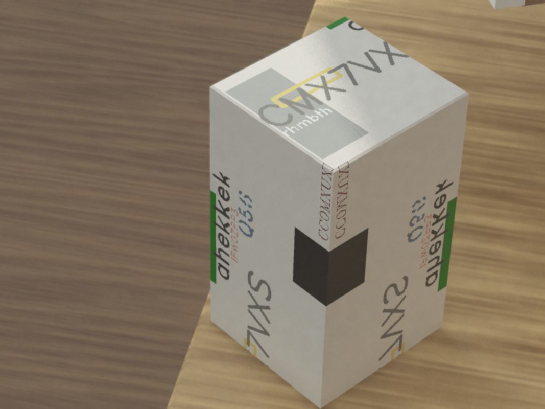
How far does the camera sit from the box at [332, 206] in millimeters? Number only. 632
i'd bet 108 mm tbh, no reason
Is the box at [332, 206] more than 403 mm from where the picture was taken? yes
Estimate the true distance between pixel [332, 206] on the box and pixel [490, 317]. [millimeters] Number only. 142
